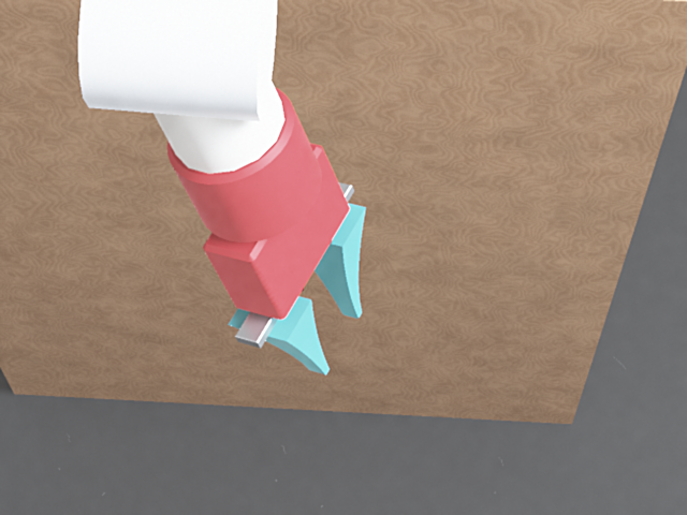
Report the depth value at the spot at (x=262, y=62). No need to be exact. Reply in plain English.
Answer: The spot at (x=262, y=62) is at a depth of 0.91 m.
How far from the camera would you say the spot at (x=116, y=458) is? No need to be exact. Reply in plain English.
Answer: The depth of the spot at (x=116, y=458) is 2.09 m.
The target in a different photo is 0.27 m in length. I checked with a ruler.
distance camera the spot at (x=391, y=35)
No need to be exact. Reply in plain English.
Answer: The camera is separated from the spot at (x=391, y=35) by 1.34 m.
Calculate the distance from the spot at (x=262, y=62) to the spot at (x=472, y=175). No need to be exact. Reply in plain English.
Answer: As the crow flies, the spot at (x=262, y=62) to the spot at (x=472, y=175) is 0.64 m.
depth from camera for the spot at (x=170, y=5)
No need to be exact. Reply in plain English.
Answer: Relative to the camera, the spot at (x=170, y=5) sits at a depth of 0.89 m.
